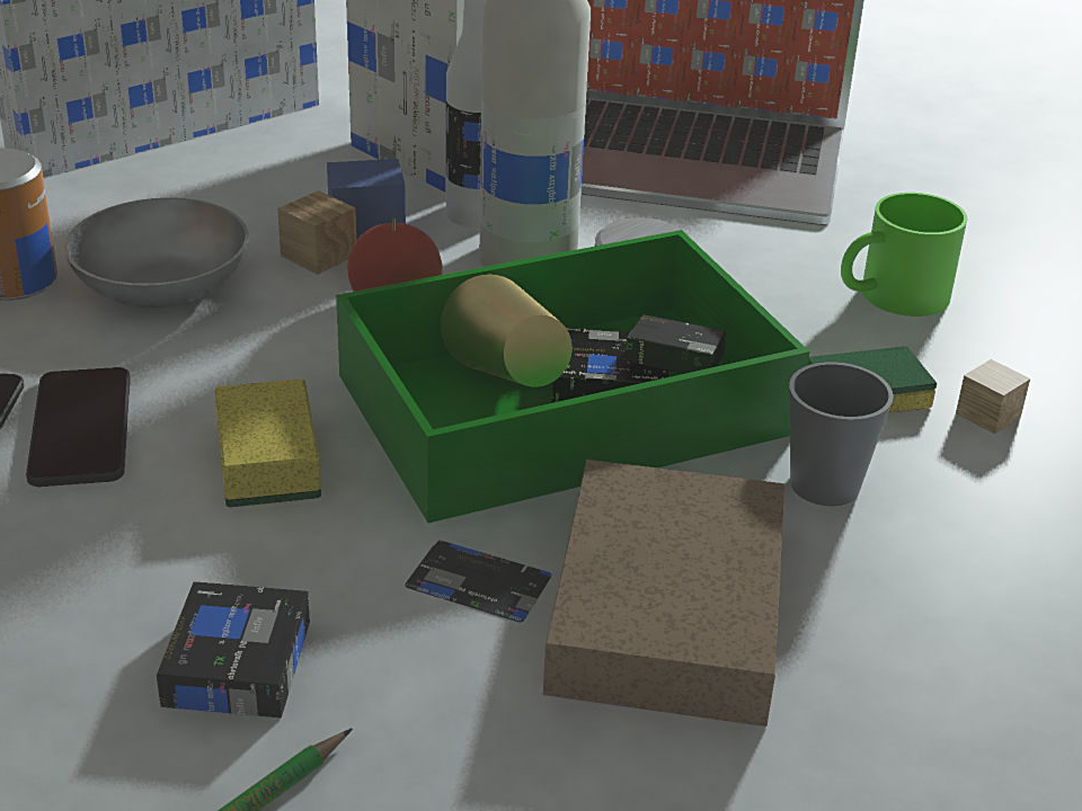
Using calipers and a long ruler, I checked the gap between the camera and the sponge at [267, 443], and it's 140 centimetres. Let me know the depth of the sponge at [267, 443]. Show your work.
Distance ≈ 140.0 cm (your figure)
Answer: 140.0 cm
